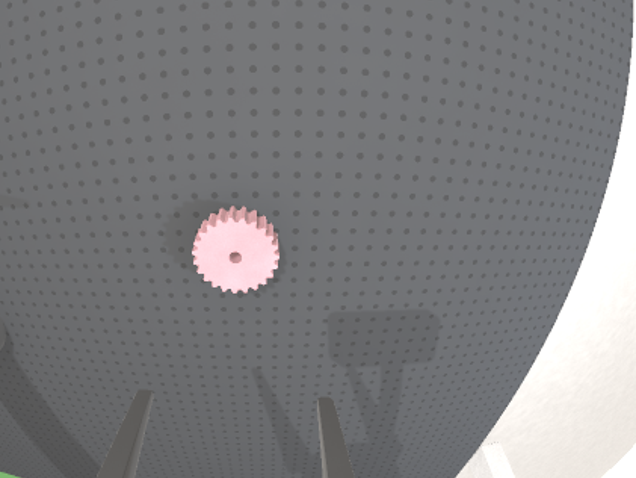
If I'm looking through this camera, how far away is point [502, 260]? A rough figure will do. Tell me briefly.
About 0.26 m.
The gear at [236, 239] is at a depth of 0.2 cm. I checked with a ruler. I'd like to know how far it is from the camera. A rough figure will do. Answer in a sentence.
Roughly 0.2 m. The 0.2 cm figure must have the wrong number or unit.
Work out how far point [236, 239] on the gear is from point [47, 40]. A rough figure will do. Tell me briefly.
About 0.16 m.
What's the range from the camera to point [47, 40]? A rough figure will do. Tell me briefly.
Close to 0.15 m.
